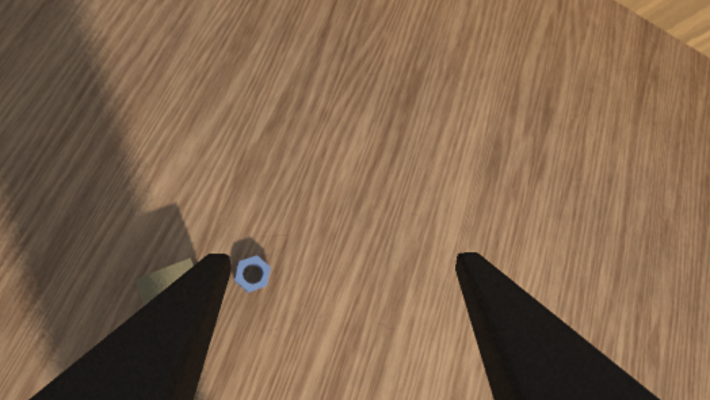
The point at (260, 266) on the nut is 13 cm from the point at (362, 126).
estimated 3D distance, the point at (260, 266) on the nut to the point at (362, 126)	13 cm
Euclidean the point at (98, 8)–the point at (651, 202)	48 cm
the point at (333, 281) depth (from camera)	30 cm
